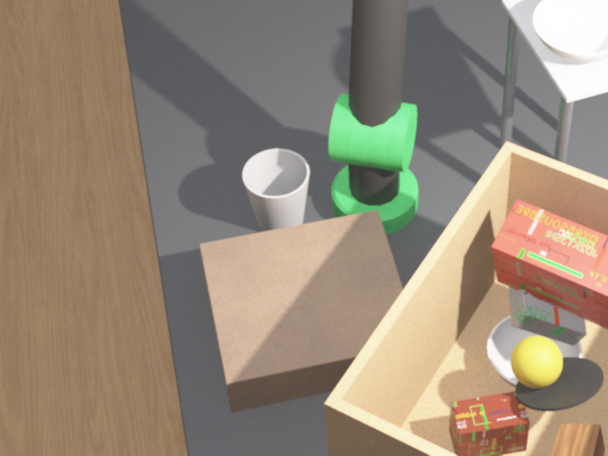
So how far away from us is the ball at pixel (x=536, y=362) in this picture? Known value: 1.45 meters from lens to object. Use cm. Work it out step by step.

Distance ≈ 145.0 cm (your figure)
No estimate is needed, so the answer is 145.0 cm.
